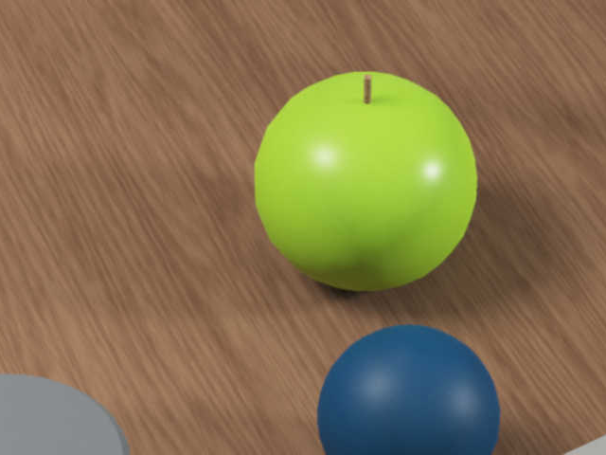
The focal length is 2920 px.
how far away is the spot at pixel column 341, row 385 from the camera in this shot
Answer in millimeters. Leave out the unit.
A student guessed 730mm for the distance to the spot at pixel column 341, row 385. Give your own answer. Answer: 855
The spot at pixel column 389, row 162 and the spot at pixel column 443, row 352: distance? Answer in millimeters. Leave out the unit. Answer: 79
